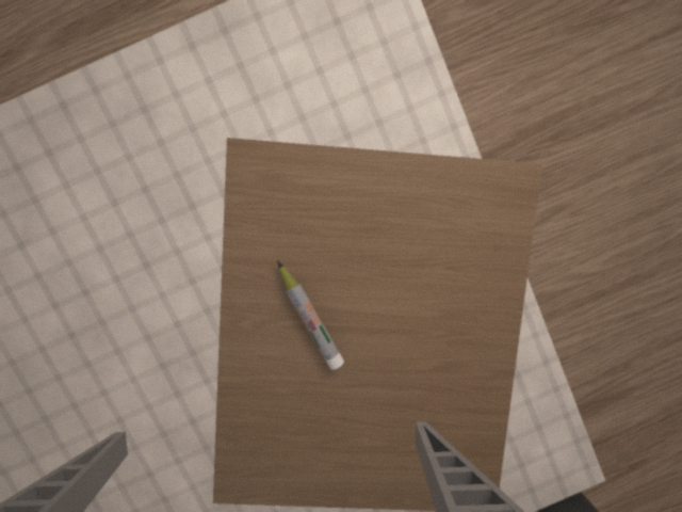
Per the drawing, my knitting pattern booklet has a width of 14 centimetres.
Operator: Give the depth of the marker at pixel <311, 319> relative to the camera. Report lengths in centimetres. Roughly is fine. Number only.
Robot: 38
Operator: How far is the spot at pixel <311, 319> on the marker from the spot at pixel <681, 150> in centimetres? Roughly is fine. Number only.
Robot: 131
